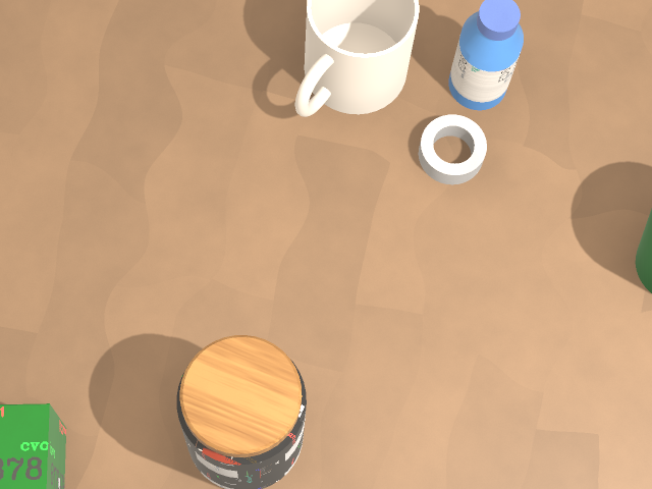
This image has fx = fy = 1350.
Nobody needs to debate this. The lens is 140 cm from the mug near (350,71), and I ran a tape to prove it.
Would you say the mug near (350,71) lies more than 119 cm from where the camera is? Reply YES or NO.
YES.

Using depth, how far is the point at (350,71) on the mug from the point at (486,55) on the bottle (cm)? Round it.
14

